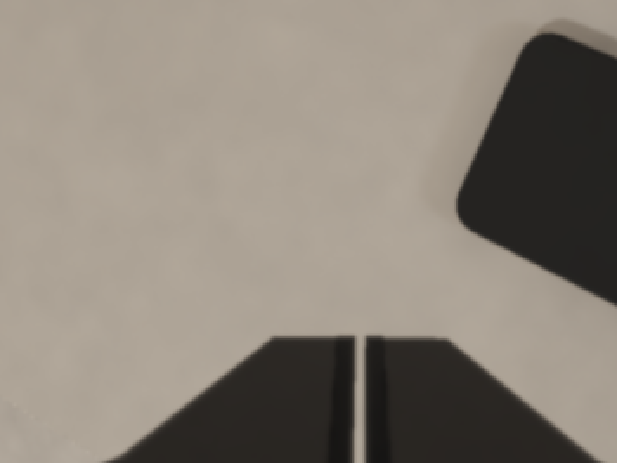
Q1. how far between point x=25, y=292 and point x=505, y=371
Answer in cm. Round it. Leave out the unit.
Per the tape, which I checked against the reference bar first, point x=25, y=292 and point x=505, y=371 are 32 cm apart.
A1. 32

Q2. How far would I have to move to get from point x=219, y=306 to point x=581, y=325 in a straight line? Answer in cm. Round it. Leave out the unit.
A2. 21

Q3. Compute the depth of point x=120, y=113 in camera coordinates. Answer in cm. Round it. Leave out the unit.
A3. 53

